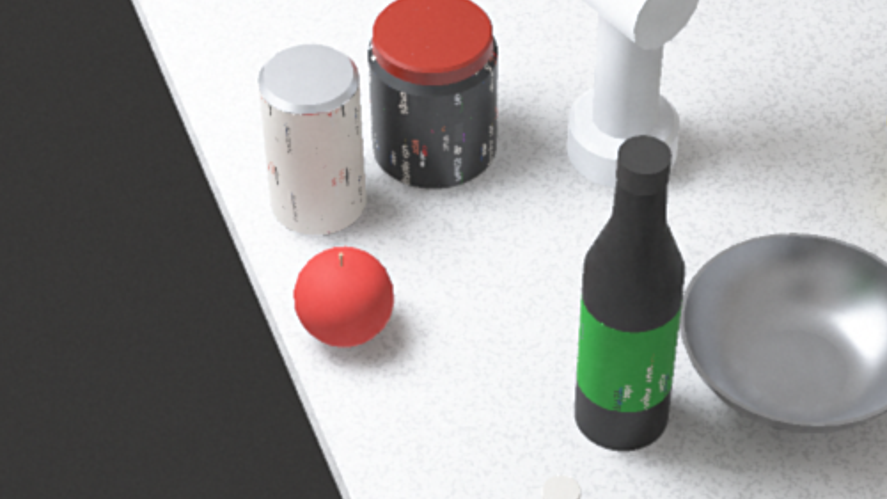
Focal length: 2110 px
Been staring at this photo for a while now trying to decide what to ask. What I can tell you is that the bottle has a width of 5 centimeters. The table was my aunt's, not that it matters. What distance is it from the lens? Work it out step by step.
Real size = 5.0 cm, as given
Opposite edges: (582, 287), (682, 298)
Apparent size = √((682 - 582)² + (298 - 287)²) = 101 px
Depth = focal length × real size / apparent size = 2110 × 5.0 / 101 = 104.5 cm
